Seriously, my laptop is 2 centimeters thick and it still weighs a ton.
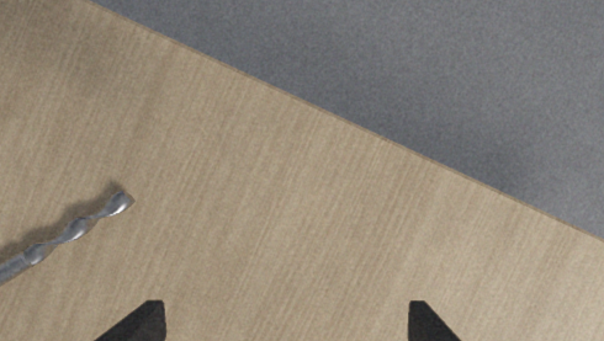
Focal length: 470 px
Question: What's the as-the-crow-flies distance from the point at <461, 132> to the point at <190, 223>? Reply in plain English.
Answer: I get 73.2 centimeters.

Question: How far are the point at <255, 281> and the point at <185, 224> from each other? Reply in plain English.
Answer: approx 4.7 centimeters

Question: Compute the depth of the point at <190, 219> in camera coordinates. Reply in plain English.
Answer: It's 24.9 centimeters away.

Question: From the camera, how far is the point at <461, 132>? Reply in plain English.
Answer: 88.1 centimeters, roughly.

